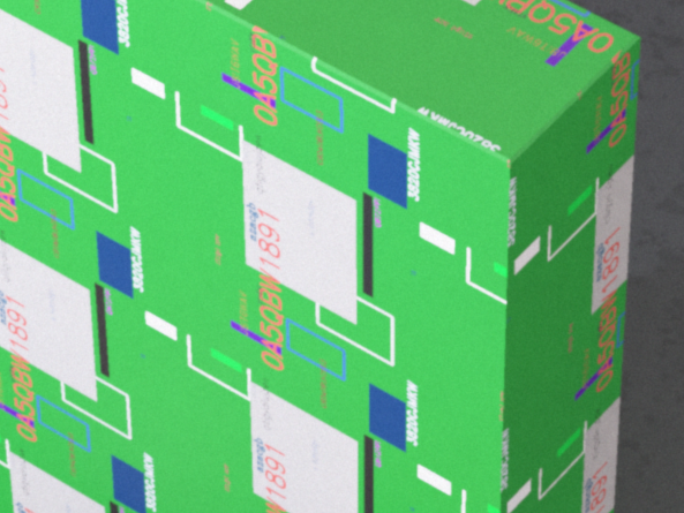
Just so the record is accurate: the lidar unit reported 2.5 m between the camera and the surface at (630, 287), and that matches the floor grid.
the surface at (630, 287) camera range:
2.5 m
